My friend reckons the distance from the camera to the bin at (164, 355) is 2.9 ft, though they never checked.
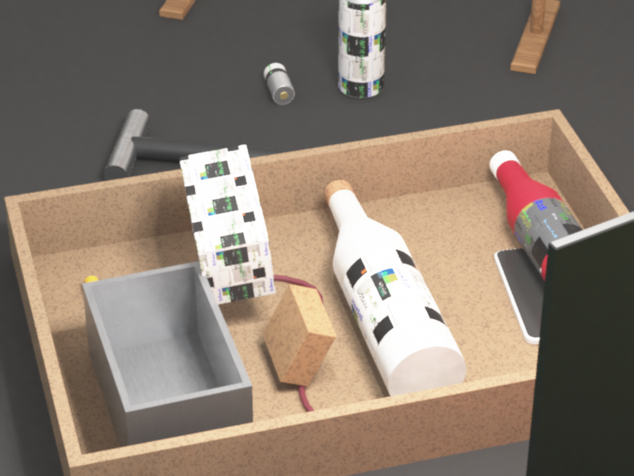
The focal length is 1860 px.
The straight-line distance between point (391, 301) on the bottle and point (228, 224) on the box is 0.6 ft.
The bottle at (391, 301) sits 5.8 ft from the camera.
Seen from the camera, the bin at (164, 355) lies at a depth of 5.9 ft.
